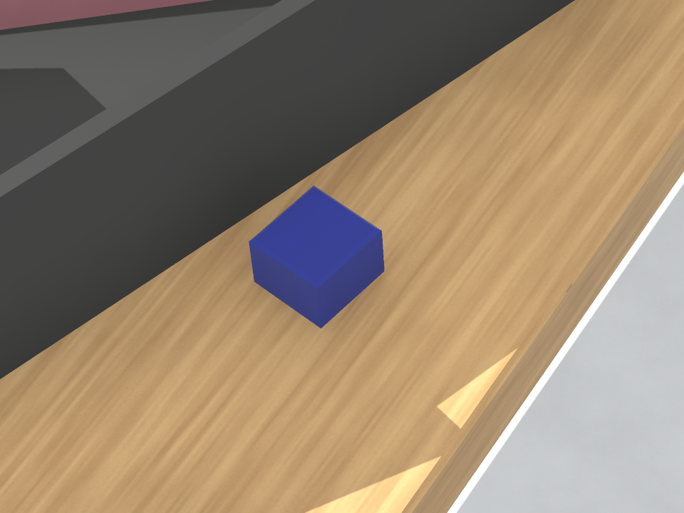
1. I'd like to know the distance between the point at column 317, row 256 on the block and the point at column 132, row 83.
About 115 millimeters.
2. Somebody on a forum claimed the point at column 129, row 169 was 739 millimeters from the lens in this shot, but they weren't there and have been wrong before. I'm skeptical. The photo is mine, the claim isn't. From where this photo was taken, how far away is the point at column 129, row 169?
About 714 millimeters.
